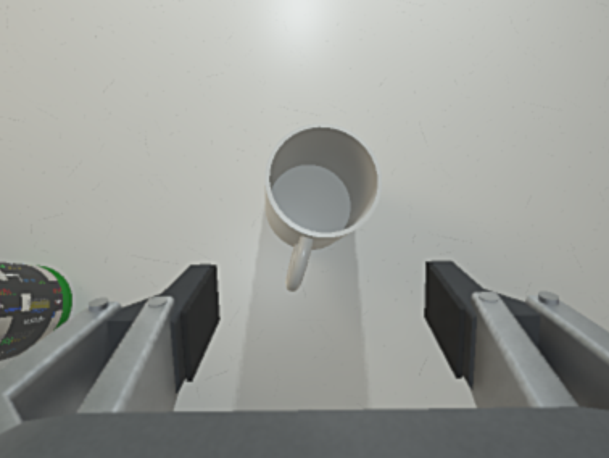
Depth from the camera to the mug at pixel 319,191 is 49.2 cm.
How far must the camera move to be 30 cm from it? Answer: 19.2 cm
